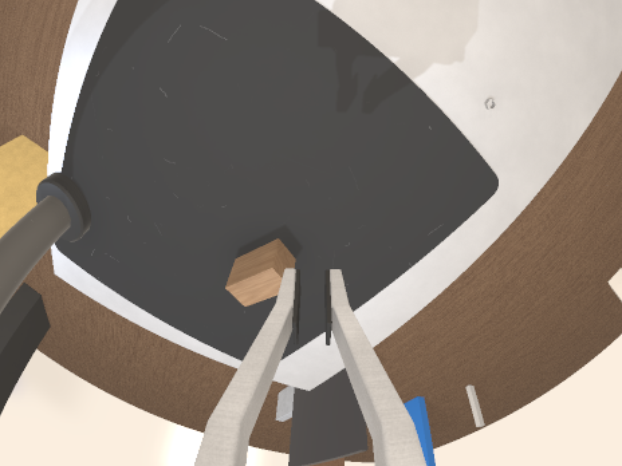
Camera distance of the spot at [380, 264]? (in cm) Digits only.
31
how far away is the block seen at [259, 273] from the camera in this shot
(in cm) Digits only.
26.4
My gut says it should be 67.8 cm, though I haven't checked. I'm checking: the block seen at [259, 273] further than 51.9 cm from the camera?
Nope
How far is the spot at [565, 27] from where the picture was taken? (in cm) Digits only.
15
